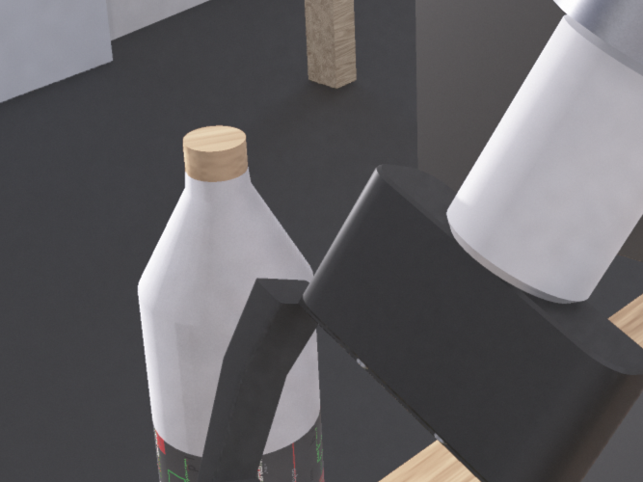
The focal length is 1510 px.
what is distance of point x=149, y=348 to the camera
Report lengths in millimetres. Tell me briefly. Approximately 756 millimetres.
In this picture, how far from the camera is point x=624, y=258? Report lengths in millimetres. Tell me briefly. Roughly 3047 millimetres from the viewpoint.
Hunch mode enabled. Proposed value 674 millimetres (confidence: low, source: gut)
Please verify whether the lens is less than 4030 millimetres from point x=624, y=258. Yes
